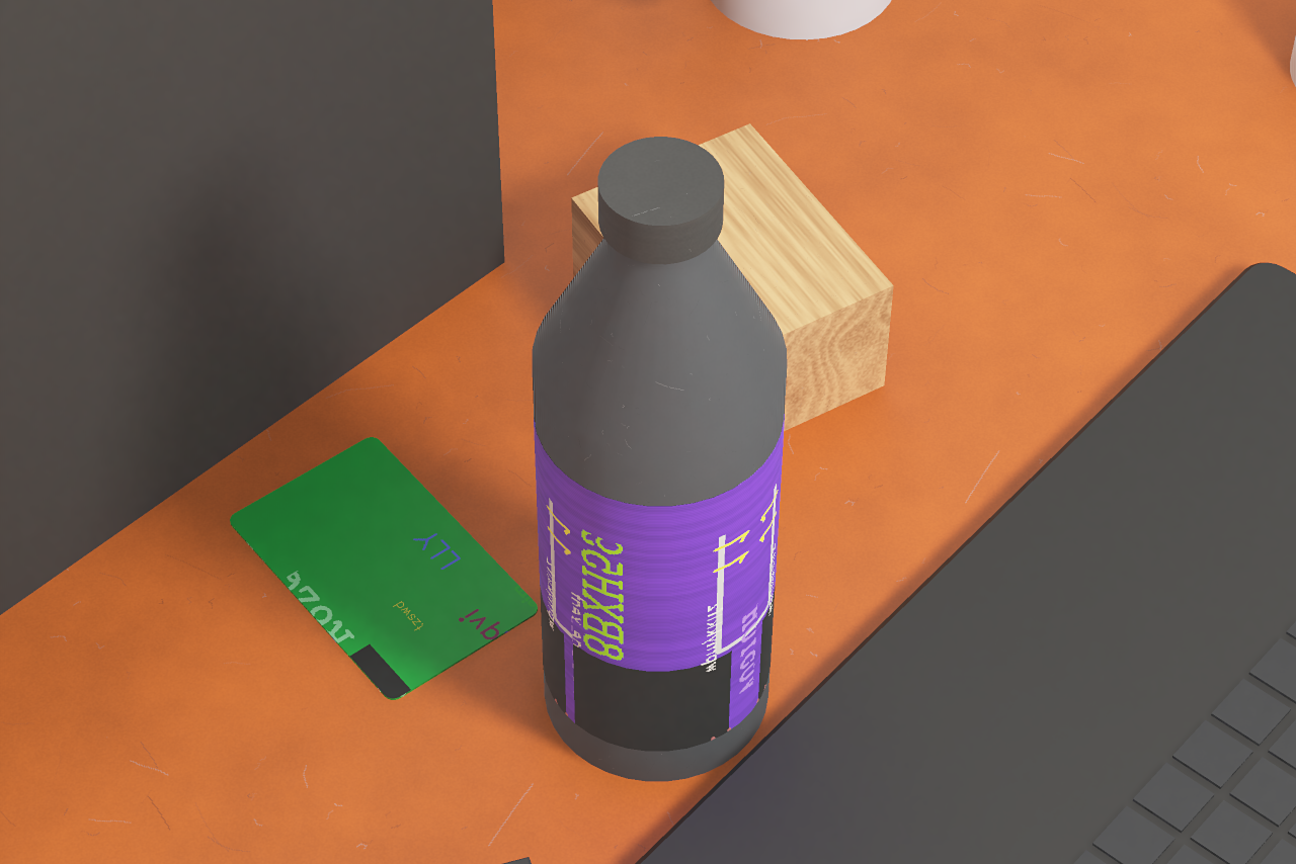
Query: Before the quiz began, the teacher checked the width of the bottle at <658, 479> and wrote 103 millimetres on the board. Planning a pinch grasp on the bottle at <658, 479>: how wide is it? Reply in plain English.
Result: The stated value is 103 millimetres.
